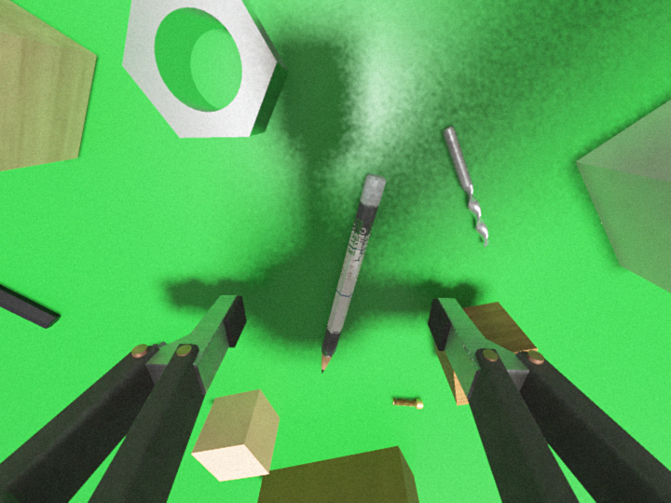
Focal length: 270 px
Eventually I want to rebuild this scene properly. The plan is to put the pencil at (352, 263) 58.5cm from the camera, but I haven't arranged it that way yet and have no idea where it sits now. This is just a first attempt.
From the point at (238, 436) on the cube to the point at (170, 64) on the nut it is 17.5cm.
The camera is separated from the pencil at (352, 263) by 12cm.
